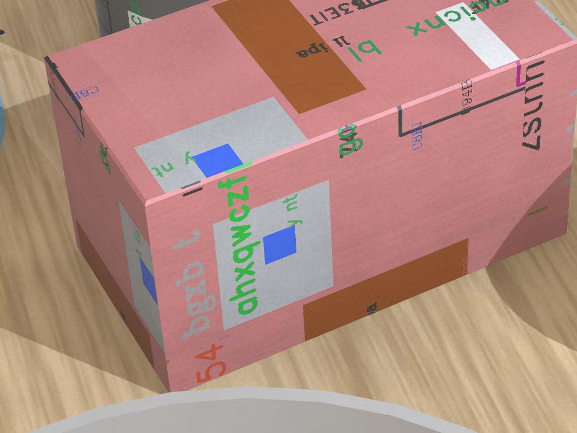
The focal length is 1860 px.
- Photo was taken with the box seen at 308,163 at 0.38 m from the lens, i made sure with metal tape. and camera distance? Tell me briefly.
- 0.38 m from the camera.
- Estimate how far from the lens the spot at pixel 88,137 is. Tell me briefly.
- Depth: 0.389 m.
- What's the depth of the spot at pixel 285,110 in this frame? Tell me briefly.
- The camera is 0.384 m from the spot at pixel 285,110.
